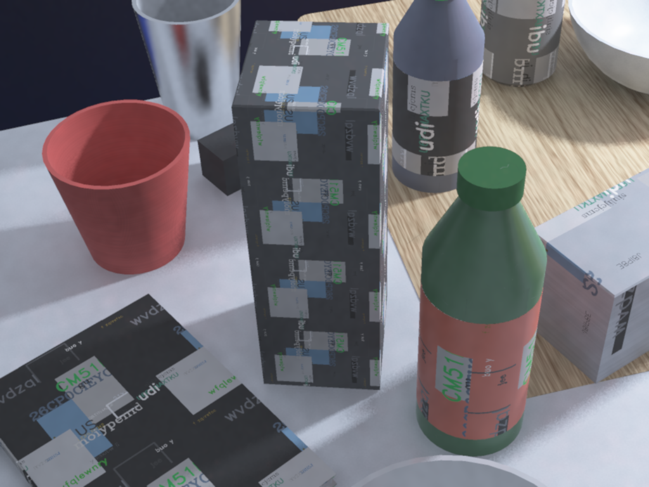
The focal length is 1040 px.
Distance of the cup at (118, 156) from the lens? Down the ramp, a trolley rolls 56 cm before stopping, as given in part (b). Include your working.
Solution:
Real size ≈ 8.1 cm
Endpoints: (70, 213), (189, 154)
Size in pixels = √((189 - 70)² + (213 - 154)²) = 133 px
Distance = focal length × real size / size in pixels = 1040 × 8.1 / 133 = 63.3 cm
